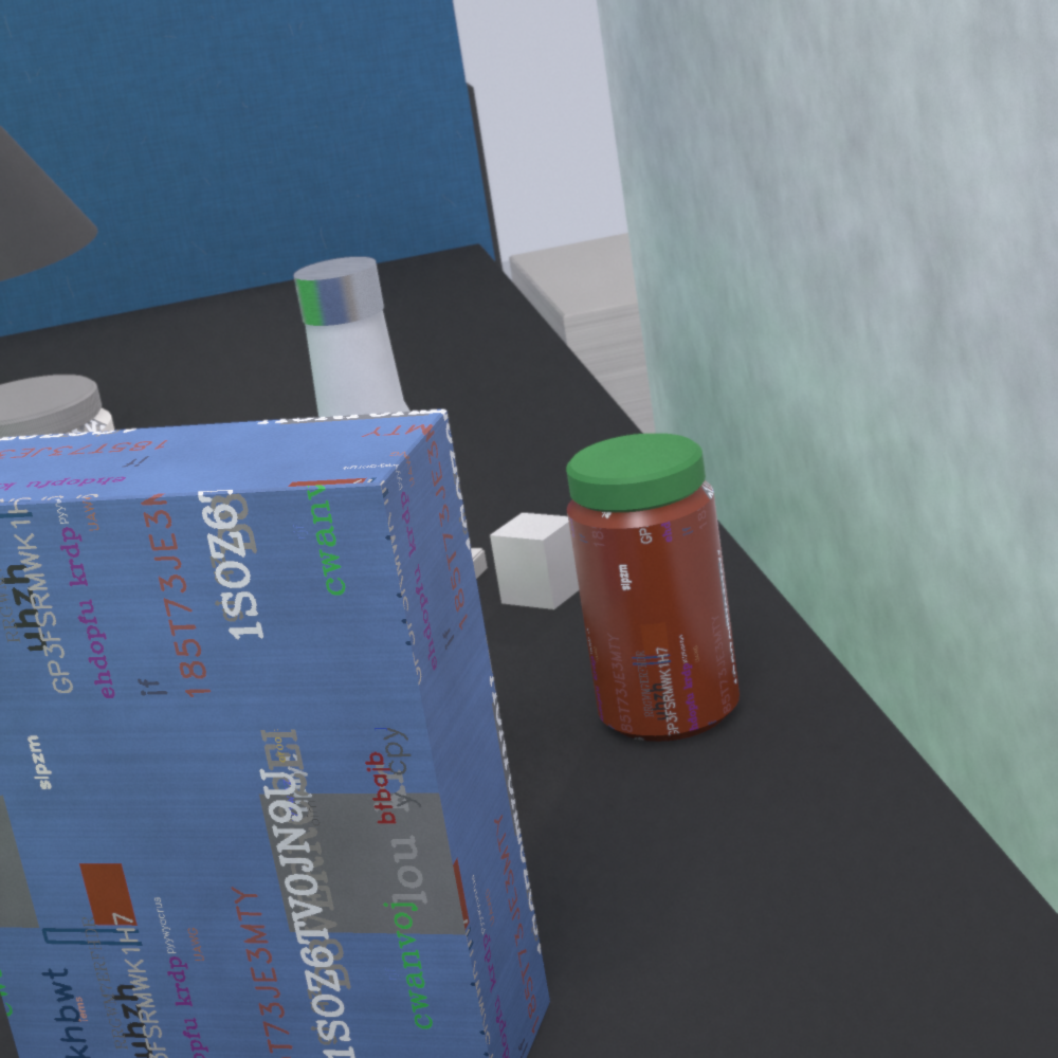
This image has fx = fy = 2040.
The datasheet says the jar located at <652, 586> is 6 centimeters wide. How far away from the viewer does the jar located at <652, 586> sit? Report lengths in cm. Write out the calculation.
True span ≈ 6.0 cm (given)
Endpoints: (580, 596), (724, 578)
Apparent span = sqrt((724 - 580)^2 + (596 - 578)^2) = 145 px
Depth = focal length * true span / apparent span = 2040 * 6.0 / 145 = 84.4 cm
